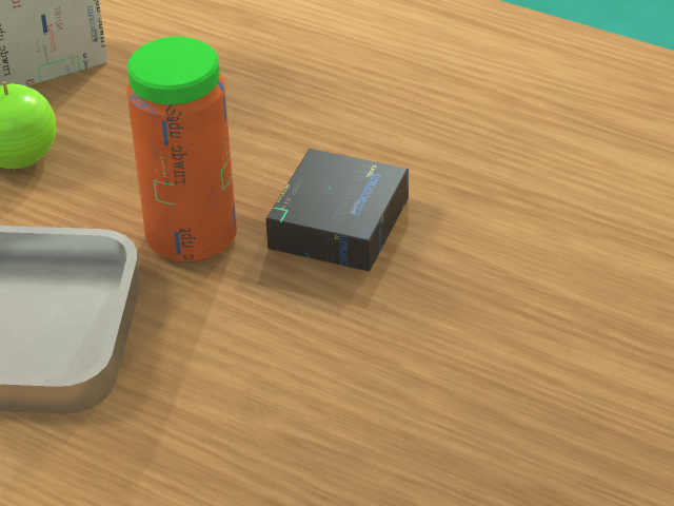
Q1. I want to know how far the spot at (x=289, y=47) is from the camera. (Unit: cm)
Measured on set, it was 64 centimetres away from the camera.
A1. 64

